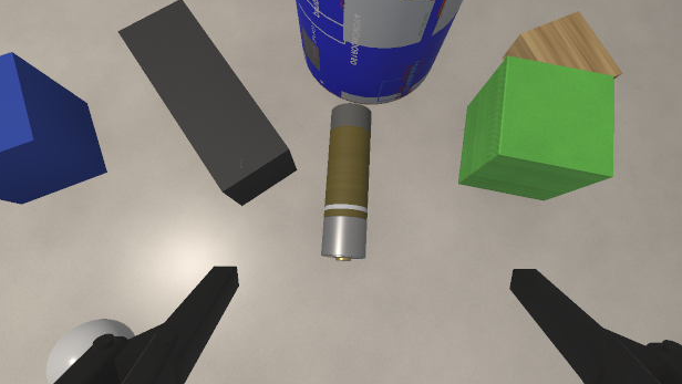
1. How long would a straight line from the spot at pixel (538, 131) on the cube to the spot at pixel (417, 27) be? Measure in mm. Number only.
56
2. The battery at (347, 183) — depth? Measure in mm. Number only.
133
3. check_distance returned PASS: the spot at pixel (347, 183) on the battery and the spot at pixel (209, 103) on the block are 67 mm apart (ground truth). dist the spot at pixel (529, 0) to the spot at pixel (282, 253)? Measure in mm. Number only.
199
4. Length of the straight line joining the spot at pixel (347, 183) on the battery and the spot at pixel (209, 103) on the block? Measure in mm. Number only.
67
